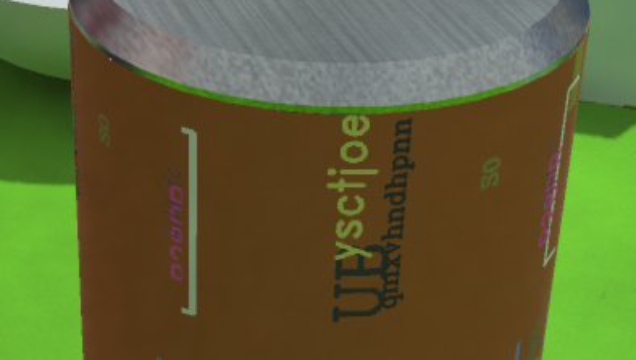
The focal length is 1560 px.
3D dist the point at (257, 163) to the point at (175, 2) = 27 mm
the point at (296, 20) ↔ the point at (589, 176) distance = 277 mm
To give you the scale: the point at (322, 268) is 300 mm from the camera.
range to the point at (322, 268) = 300 mm
